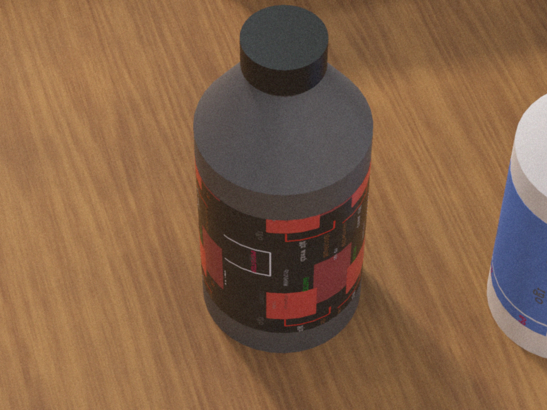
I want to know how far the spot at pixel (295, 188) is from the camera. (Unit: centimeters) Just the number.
56.2

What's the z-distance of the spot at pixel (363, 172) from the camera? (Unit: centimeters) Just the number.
58.1

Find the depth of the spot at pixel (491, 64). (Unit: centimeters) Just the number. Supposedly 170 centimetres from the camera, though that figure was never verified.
73.8

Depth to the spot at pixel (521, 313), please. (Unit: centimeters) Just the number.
63.1

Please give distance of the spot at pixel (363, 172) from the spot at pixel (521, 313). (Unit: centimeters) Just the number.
9.8

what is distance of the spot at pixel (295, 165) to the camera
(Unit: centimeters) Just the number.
55.9

